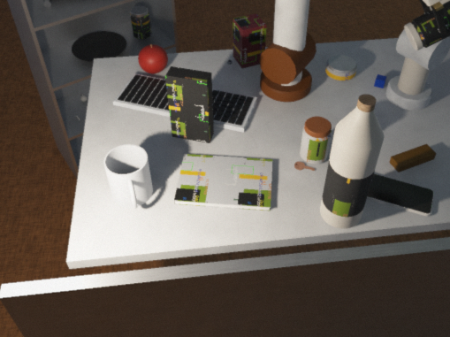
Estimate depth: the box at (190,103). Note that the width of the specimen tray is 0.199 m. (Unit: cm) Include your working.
Physical span ≈ 10.3 cm
Endpoints: (169, 105), (212, 103)
Apparent span = √((212 − 169)² + (105 − 103)²) = 43 px
Focal length ≈ 510 px
Distance = focal length × physical span ÷ apparent span = 510 × 10.3 ÷ 43 = 122.2 cm
